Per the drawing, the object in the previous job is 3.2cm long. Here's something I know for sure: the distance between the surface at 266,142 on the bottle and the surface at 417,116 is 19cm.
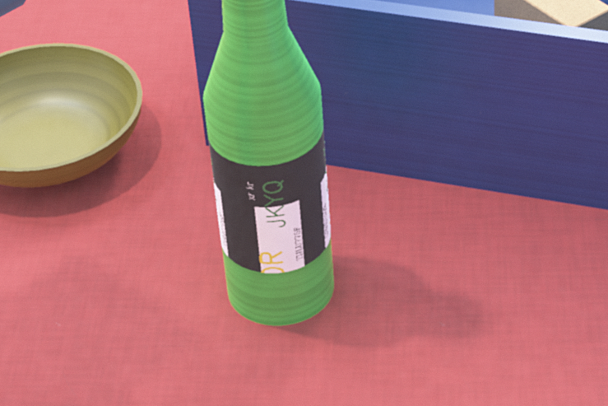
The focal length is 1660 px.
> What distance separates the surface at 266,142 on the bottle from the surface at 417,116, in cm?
19cm.
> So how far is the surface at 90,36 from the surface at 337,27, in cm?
Roughly 29cm.
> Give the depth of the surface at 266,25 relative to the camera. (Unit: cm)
Roughly 94cm.
